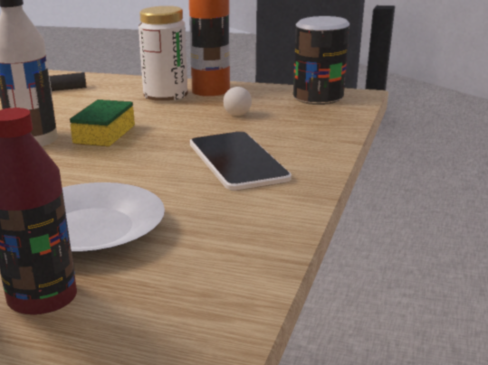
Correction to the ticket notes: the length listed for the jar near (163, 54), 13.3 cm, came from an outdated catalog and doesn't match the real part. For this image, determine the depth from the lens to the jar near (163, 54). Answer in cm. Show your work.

True size ≈ 13.5 cm
Opposite edges: (161, 6), (165, 103)
Size in pixels = √((165 - 161)² + (103 - 6)²) = 97 px
Focal length ≈ 680 px
Distance = focal length · true size / size in pixels = 680 · 13.5 / 97 = 94.6 cm
